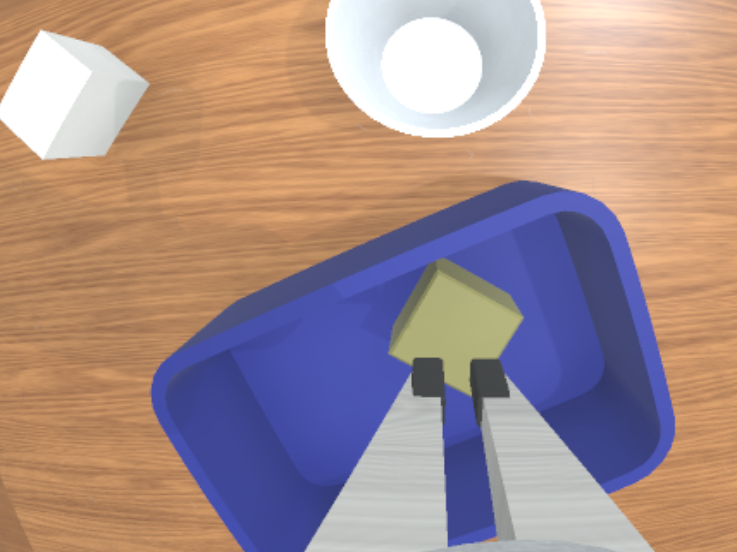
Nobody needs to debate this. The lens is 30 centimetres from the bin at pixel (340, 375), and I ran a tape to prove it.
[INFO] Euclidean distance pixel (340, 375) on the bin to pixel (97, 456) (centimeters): 19
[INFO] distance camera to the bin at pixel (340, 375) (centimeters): 30
